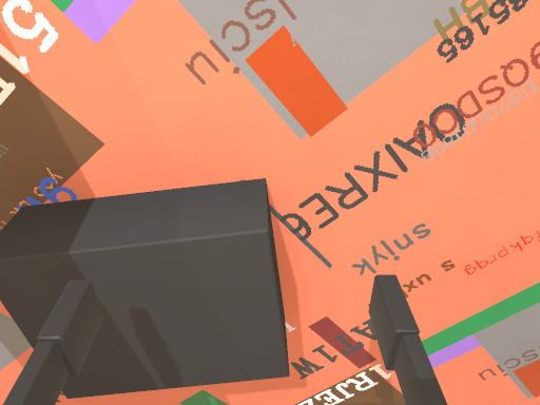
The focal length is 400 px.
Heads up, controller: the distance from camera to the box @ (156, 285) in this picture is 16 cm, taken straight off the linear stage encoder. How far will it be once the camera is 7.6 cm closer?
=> It works out to 8.4 cm.
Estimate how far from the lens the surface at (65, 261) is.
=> In camera coordinates, the surface at (65, 261) has a depth of 15.2 cm.
